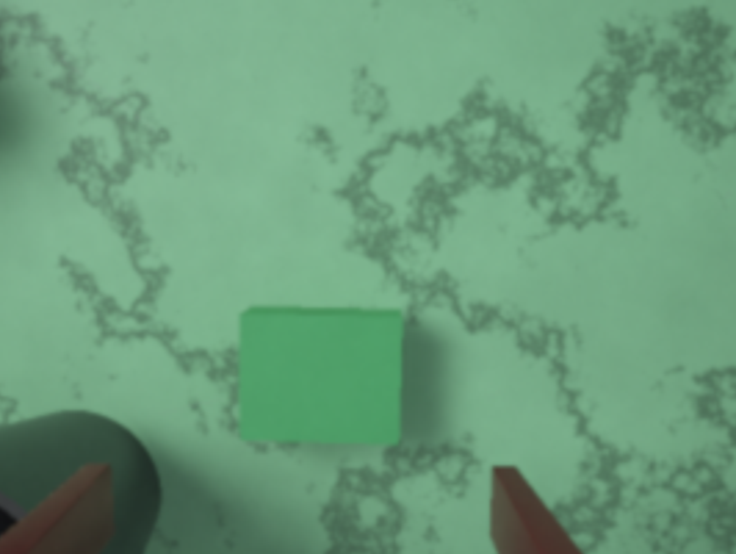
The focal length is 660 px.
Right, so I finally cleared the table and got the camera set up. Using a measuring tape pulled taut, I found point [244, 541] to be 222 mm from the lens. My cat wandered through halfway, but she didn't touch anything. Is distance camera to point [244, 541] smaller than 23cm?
yes
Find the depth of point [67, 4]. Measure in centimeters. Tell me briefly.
21cm from the camera.
